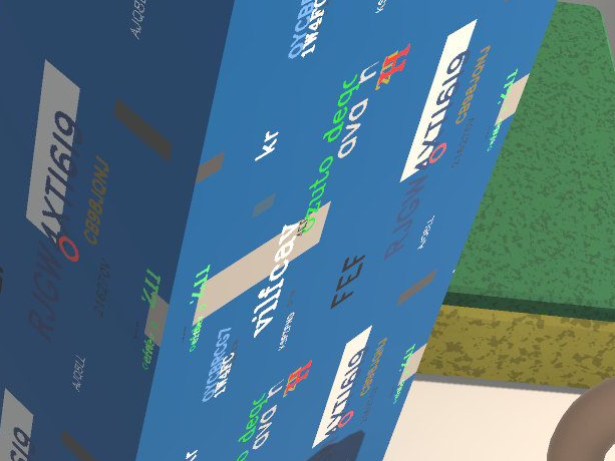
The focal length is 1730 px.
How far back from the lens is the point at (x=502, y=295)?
Roughly 34.4 centimetres.
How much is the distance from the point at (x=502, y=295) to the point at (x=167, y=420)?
Roughly 12.4 centimetres.
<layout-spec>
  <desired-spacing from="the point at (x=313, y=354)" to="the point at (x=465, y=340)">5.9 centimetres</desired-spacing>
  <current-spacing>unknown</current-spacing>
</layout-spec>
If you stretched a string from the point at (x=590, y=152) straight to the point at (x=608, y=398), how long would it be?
Roughly 10 centimetres.
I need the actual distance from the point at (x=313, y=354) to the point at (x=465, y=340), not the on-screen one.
Roughly 9.6 centimetres.
